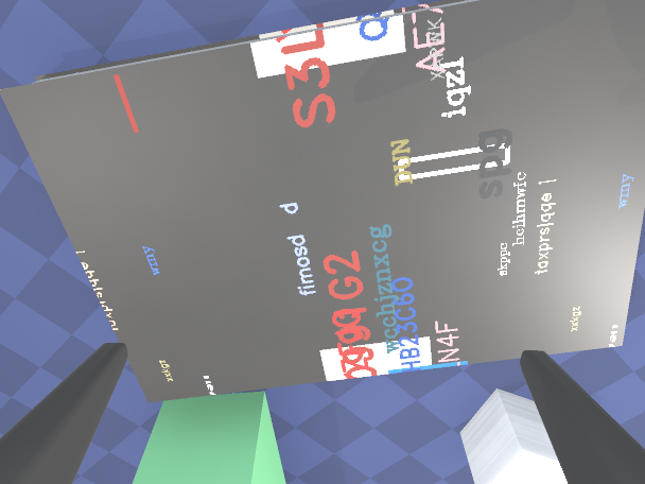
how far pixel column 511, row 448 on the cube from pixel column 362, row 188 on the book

about 162 mm

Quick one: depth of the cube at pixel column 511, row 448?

about 251 mm

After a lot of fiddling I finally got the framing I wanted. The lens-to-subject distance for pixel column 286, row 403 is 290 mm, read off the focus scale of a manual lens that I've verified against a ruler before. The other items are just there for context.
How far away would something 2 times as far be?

580 mm

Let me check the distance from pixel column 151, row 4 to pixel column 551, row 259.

about 193 mm

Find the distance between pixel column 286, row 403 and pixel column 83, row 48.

about 212 mm

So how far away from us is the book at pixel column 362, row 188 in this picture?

about 194 mm

